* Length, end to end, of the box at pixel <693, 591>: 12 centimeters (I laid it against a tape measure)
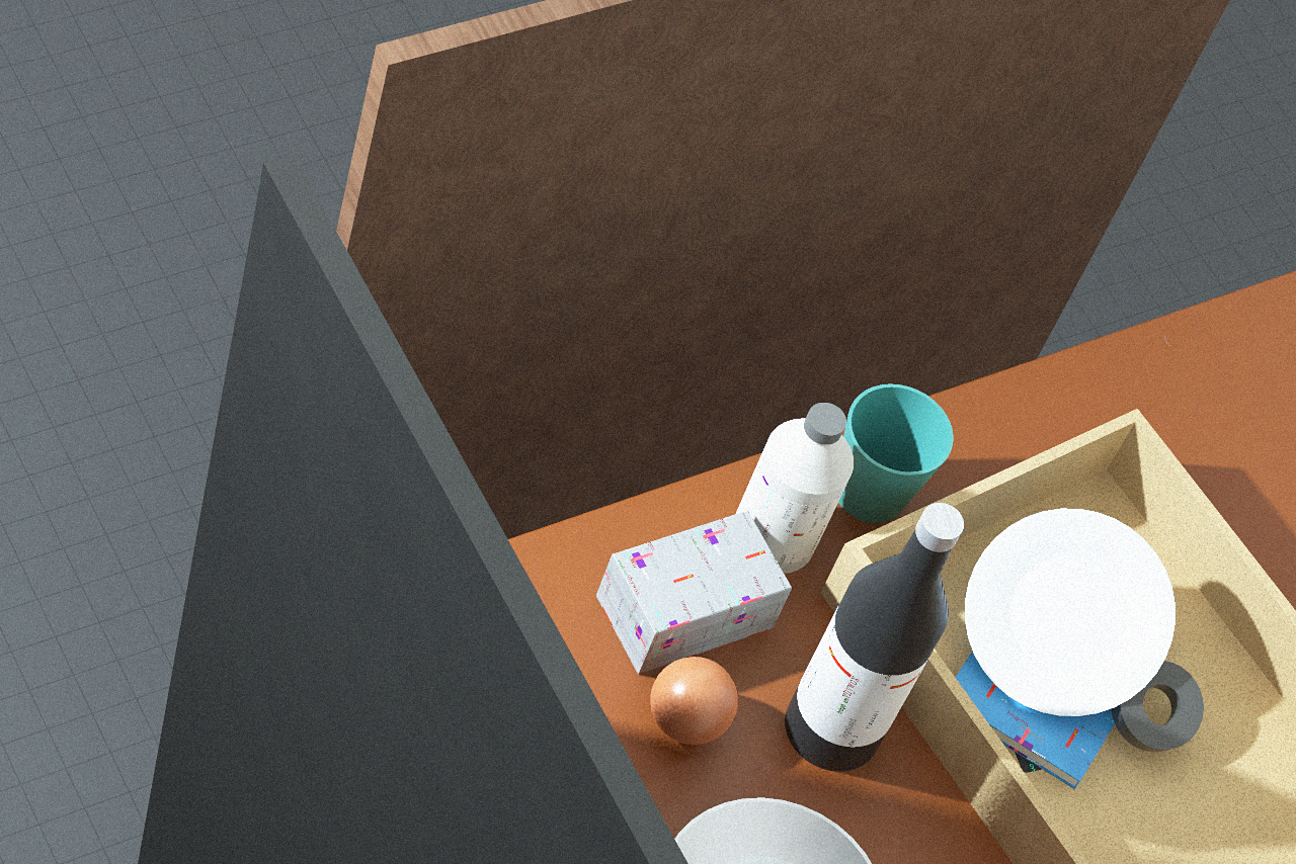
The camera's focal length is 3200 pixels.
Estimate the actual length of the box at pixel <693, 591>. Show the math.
Real span = 12.0 cm (given)
No estimate is needed, so the answer is 12.0 cm.
